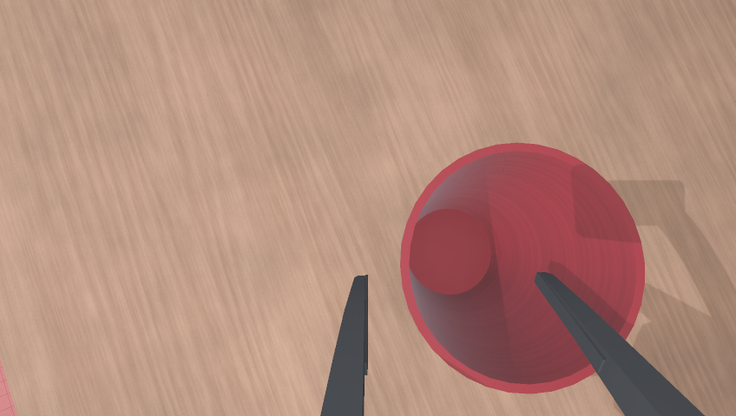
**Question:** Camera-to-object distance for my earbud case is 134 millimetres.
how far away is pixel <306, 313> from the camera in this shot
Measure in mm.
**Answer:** The depth is 191 millimetres.

